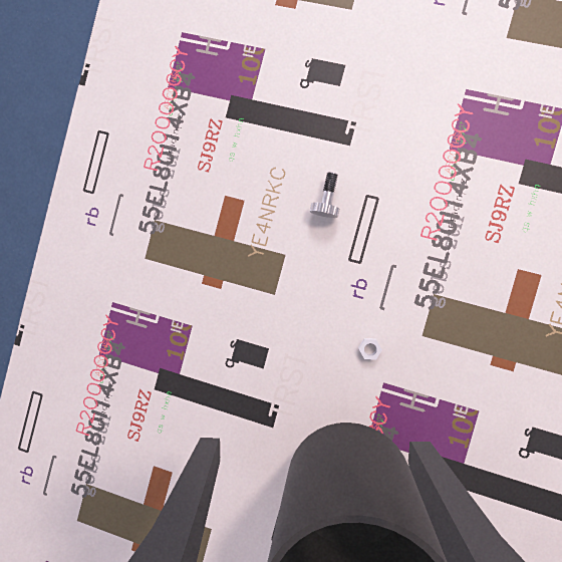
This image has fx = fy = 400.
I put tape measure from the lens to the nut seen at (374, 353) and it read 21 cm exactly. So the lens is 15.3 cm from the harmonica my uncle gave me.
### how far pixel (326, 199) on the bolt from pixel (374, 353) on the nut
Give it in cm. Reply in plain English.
Measured in 3D, the distance from pixel (326, 199) on the bolt to pixel (374, 353) on the nut is 8.5 cm.

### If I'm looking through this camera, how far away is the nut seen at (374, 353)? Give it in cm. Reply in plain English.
Relative to the camera, the nut seen at (374, 353) sits at a depth of 21 cm.

